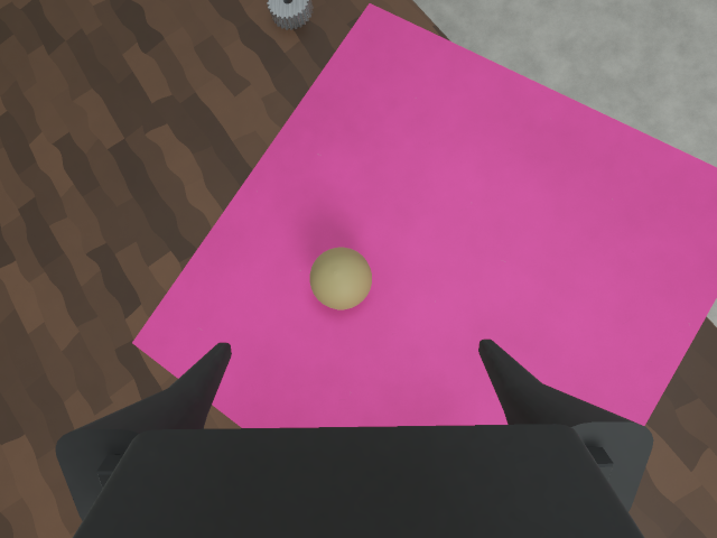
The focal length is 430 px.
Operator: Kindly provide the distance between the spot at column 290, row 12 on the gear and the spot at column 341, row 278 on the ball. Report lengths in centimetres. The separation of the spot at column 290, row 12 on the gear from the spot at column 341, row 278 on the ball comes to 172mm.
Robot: 17.2 centimeters
